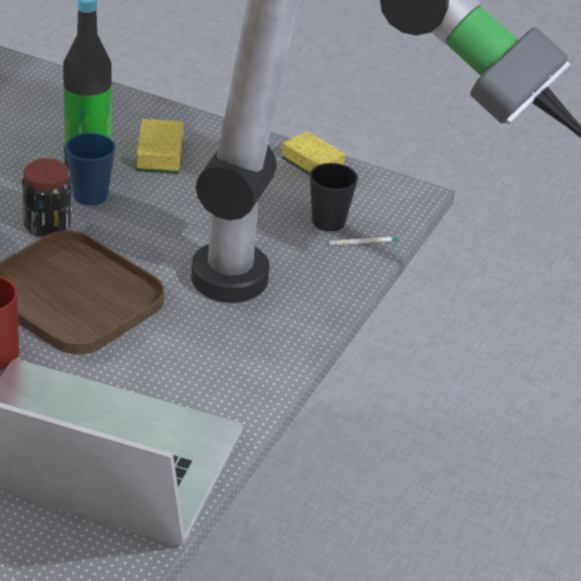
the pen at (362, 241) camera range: 2.51 metres
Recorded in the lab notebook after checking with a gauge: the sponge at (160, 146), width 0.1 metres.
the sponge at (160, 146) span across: 0.1 metres
